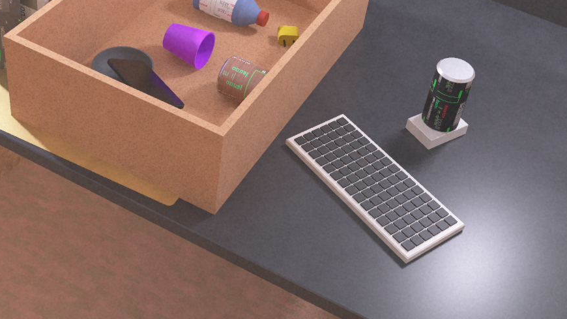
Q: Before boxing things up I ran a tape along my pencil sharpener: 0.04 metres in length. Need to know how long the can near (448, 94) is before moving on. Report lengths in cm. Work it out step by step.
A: Distance from the camera ≈ 151.2 cm
Opposite edges: (437, 130), (459, 59)
Apparent span = √((459 - 437)² + (130 - 59)²) = 74 px
Focal length ≈ 880 px
Physical span = distance from the camera × apparent span / focal length = 151.2 × 74 / 880 = 12.7 cm
